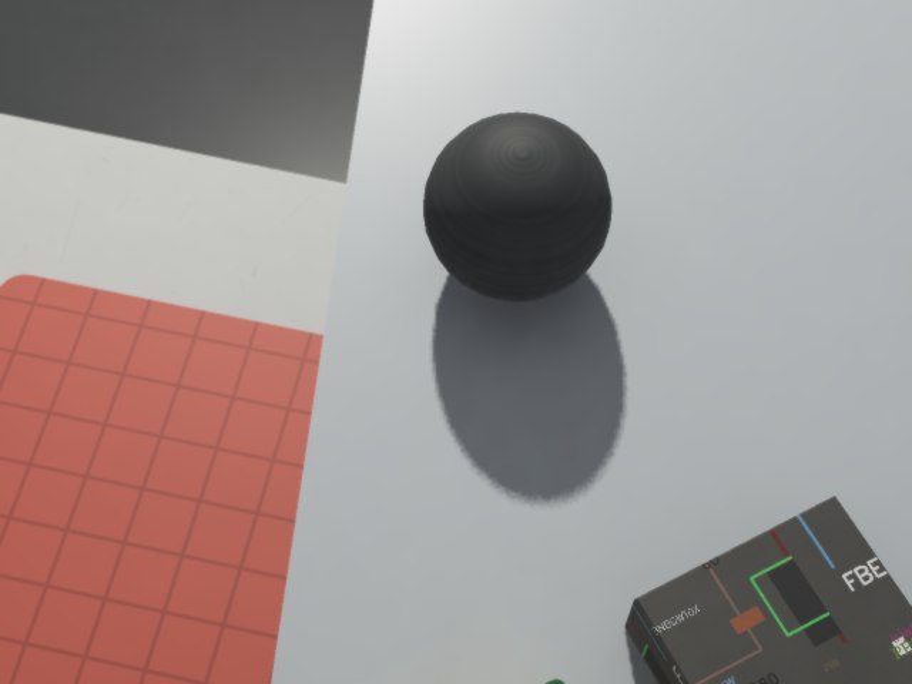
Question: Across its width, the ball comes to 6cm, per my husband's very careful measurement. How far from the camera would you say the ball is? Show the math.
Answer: True size = 6.0 cm, as given
Edges: (423, 207), (610, 207)
Apparent size = 610 − 423 = 187 px
Focal length ≈ 1610 px
Distance from the camera = focal length × true size / apparent size = 1610 × 6.0 / 187 = 51.7 cm
